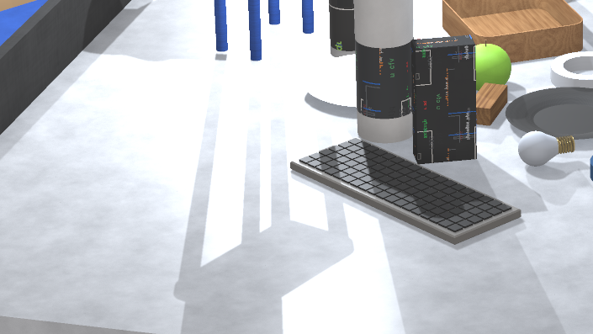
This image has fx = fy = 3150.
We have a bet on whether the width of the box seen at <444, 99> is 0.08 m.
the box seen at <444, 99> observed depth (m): 4.65
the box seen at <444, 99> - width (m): 0.09
